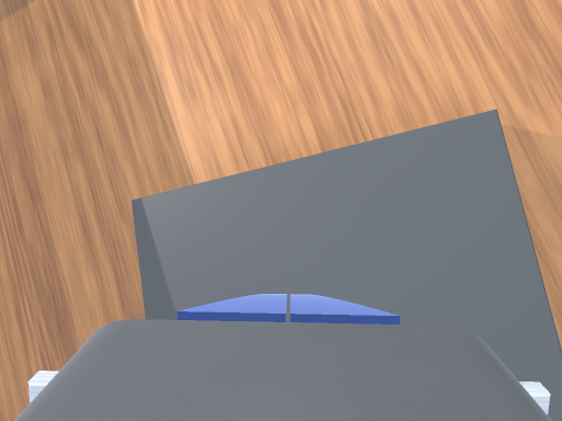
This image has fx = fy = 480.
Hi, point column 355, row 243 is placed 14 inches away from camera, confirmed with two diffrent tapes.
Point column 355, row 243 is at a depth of 14 inches.
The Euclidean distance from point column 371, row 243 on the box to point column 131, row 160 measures 10 inches.
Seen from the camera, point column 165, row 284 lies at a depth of 16 inches.
